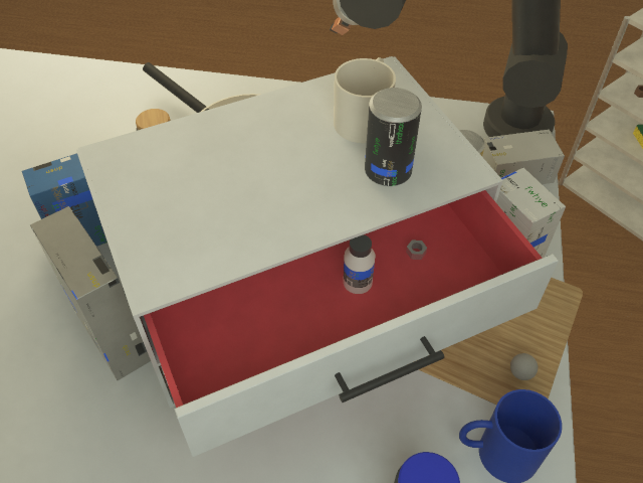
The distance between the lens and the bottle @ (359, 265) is 90 cm.
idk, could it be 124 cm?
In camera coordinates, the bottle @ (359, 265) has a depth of 90 cm.
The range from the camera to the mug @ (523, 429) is 95 cm.
